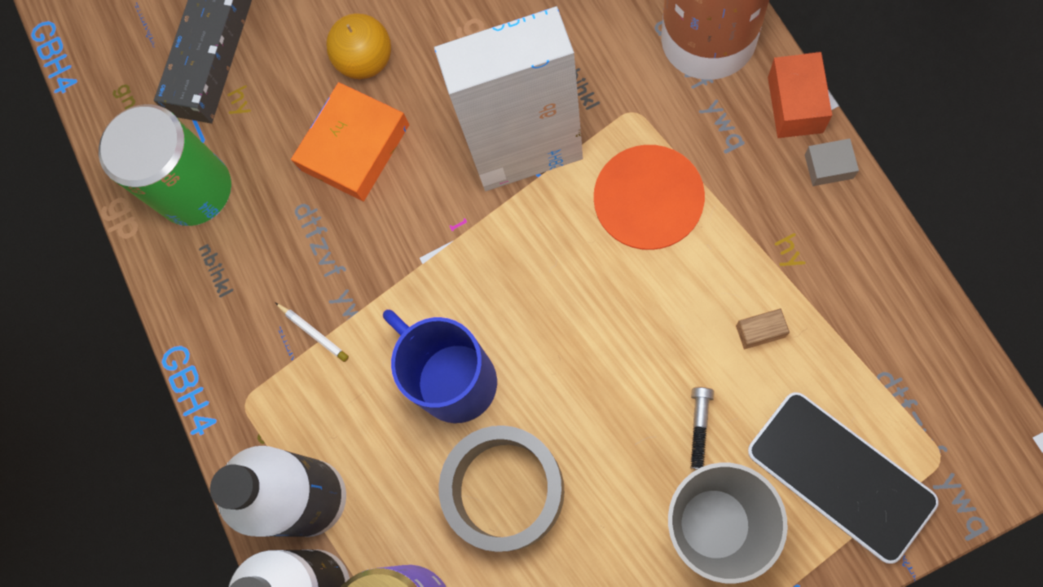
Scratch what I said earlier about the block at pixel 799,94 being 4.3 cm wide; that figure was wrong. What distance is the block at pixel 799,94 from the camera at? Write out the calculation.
Real size ≈ 4.7 cm
Edges: (772, 99), (827, 90)
Size in pixels = √((827 − 772)² + (99 − 90)²) = 56 px
Focal length ≈ 950 px
Distance = focal length × real size / size in pixels = 950 × 4.7 / 56 = 79.7 cm
